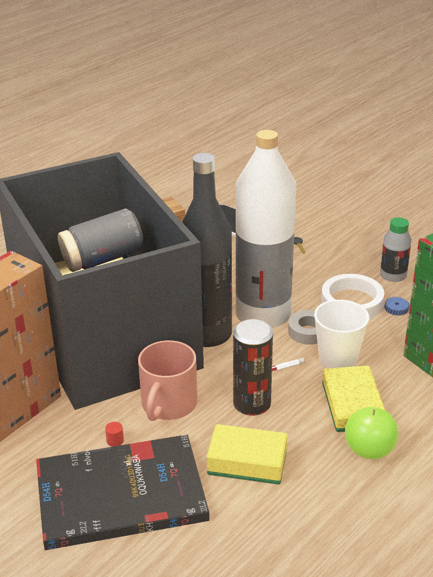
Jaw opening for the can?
My estimate is 52 millimeters.
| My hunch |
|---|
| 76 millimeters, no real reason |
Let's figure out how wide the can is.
That'd be about 52 millimeters.
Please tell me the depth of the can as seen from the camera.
It's roughly 1230 millimeters from the lens.
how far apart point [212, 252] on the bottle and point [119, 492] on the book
It comes to 363 millimeters.
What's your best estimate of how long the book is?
Estimated 200 millimeters.
